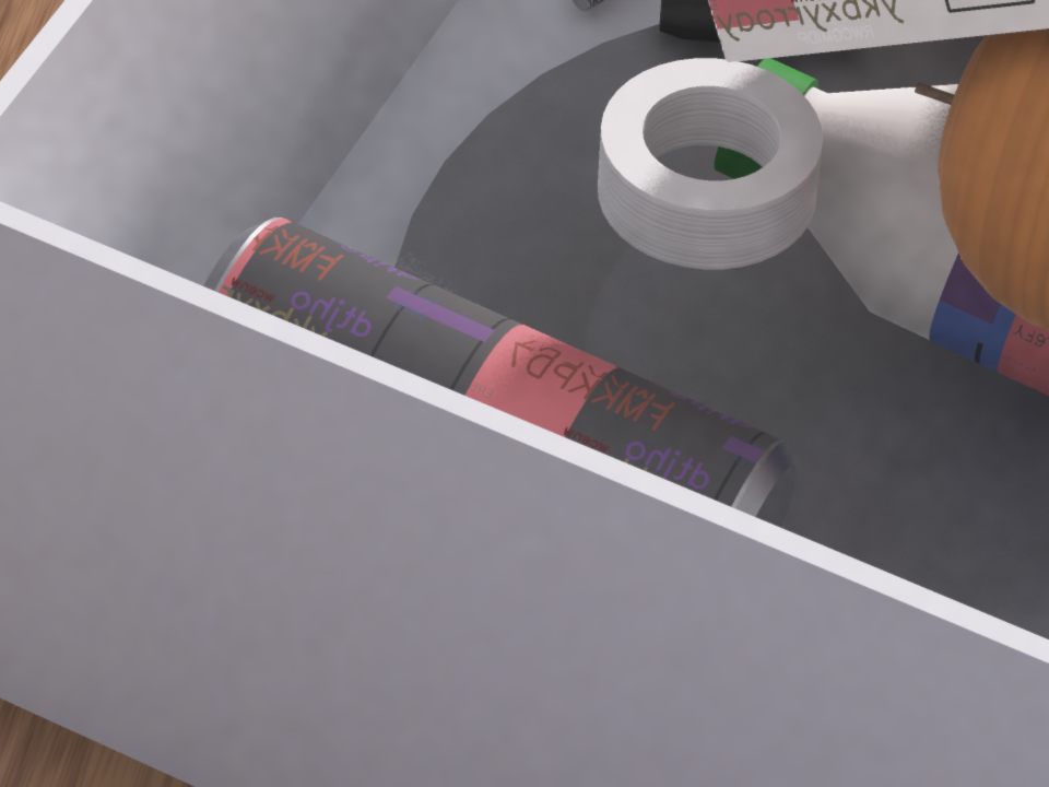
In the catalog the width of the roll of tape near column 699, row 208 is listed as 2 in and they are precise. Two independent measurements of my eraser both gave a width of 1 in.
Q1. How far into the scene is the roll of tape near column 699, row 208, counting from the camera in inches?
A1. 39.3 in.

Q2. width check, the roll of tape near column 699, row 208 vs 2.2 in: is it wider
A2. No.

